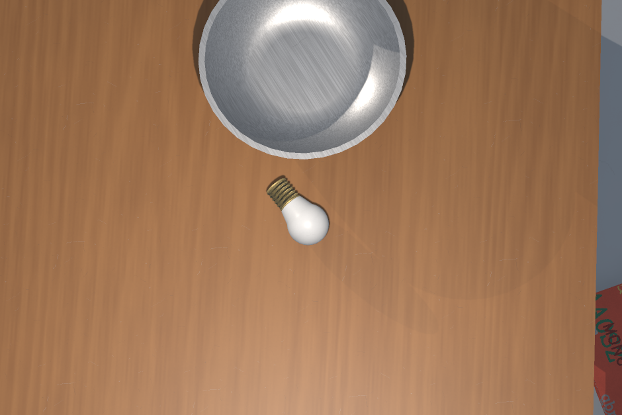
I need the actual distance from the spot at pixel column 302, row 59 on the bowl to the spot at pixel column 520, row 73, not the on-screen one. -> 0.11 meters
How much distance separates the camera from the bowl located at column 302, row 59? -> 1.39 meters
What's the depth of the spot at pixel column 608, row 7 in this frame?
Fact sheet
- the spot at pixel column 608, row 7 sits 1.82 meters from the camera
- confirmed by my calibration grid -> 1.82 meters
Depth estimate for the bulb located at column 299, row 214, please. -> 1.36 meters
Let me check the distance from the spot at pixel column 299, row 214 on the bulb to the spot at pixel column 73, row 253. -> 0.11 meters
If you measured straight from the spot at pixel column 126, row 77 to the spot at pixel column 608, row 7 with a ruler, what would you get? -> 0.52 meters
